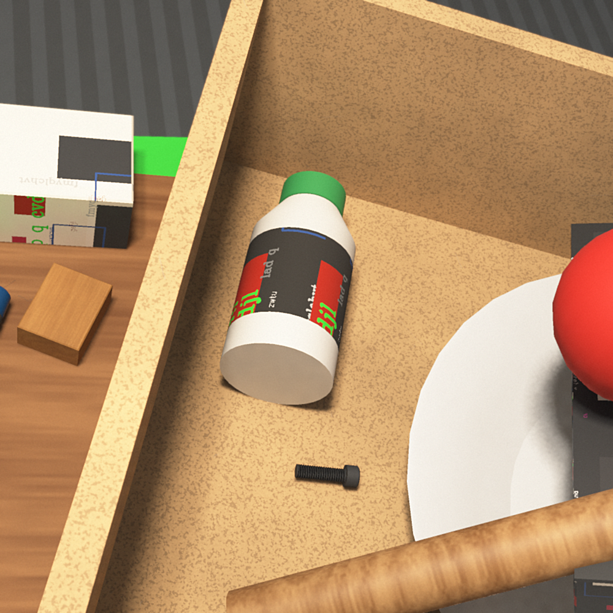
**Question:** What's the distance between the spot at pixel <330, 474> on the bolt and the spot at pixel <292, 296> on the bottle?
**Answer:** 0.075 metres.

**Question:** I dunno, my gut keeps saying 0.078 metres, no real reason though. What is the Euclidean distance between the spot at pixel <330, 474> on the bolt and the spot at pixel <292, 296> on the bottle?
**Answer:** 0.075 metres.

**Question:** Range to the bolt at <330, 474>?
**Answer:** 0.419 metres.

